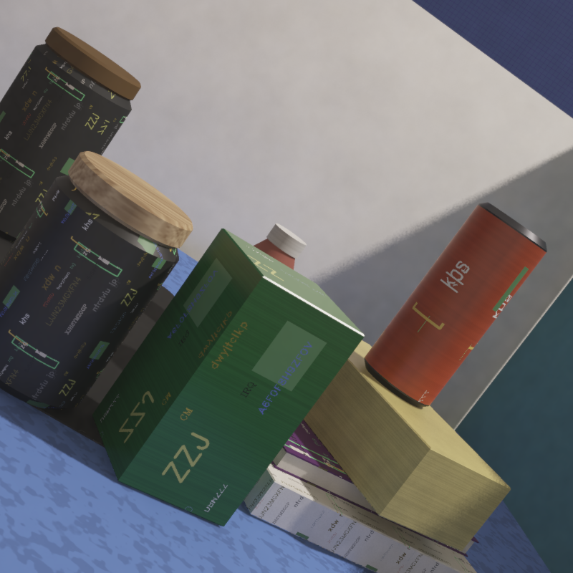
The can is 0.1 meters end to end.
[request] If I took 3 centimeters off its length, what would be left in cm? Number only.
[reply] 7
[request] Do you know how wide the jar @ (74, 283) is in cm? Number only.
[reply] 5.7
